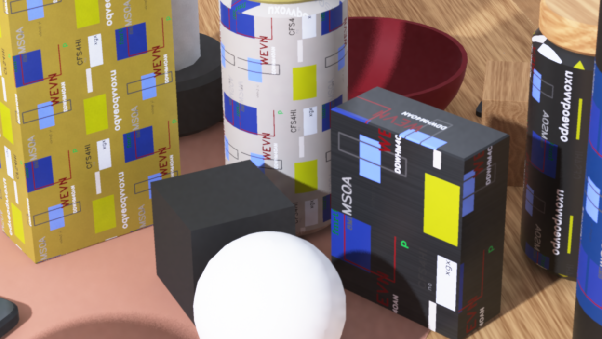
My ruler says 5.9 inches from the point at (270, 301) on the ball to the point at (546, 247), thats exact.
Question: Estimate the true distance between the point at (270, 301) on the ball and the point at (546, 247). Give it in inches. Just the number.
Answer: 5.9

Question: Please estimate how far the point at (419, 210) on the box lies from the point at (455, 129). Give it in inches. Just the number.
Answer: 1.4

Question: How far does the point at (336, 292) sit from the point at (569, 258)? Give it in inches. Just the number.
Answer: 4.9

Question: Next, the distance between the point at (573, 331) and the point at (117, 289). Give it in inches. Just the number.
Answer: 7.7

